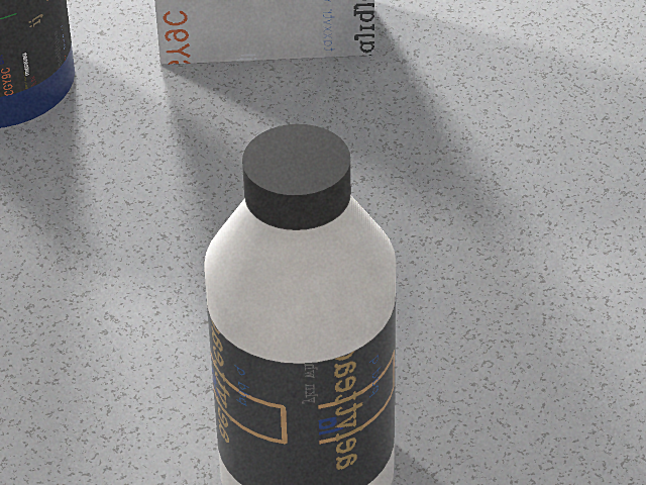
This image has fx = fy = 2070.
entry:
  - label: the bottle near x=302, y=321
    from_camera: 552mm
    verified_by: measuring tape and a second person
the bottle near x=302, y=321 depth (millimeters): 552
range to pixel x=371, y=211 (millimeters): 714
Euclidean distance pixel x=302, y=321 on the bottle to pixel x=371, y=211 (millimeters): 167
